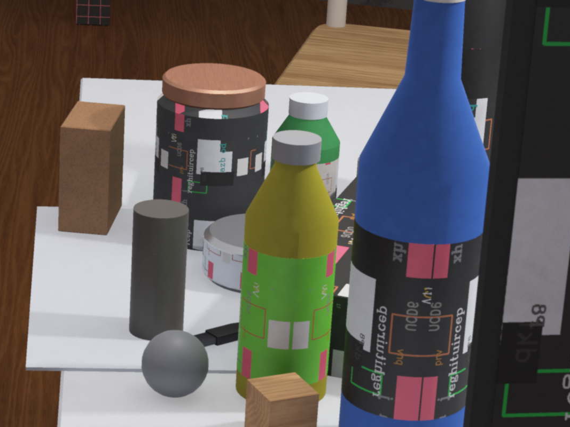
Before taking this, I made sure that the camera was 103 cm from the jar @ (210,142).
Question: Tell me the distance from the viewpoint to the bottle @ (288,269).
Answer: 85 cm

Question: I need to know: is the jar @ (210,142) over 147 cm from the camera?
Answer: no

